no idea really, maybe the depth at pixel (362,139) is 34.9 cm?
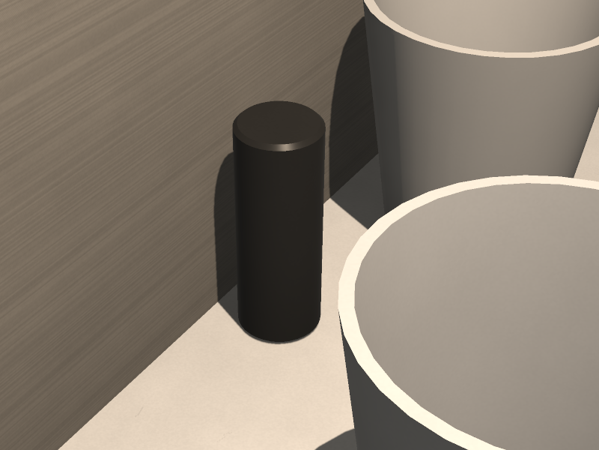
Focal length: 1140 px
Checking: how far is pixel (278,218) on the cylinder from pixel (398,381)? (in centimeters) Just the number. 7.9
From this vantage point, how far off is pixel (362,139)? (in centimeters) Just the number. 41.1
